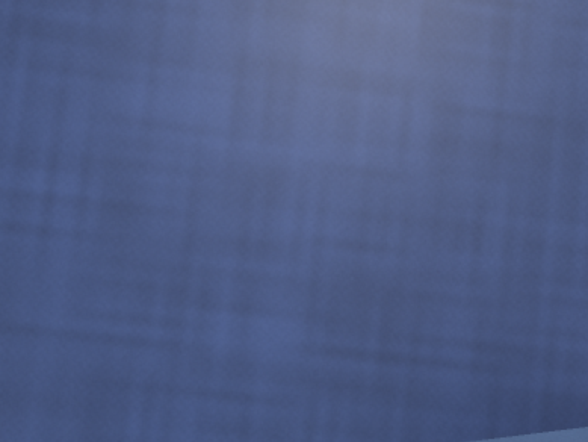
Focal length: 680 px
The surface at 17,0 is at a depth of 15.9cm.
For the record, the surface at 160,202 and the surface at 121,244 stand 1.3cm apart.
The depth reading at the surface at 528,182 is 16.6cm.
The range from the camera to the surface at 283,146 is 15.9cm.
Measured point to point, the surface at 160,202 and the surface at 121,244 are 1.3cm apart.
